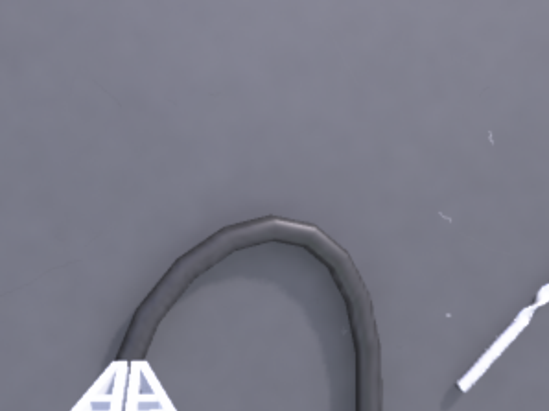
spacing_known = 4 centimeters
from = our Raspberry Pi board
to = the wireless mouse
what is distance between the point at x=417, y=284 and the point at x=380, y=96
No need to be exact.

Straight line: 5 centimeters.

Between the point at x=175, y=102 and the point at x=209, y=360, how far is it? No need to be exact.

Looks like 6 centimeters.

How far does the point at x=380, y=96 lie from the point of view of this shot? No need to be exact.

Somewhere near 21 centimeters.

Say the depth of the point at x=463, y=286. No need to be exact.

That's 21 centimeters.

